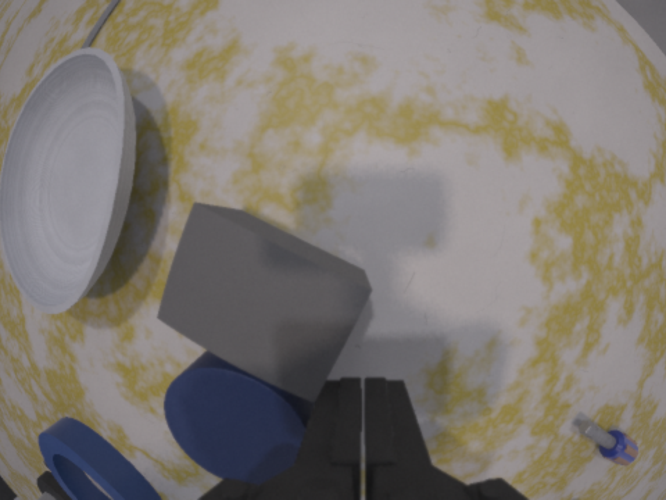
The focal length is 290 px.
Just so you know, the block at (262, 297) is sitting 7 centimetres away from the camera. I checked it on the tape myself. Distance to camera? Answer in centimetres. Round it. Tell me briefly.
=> The camera is 7 centimetres from the block at (262, 297).
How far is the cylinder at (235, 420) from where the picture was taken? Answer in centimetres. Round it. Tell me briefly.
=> 7 centimetres.
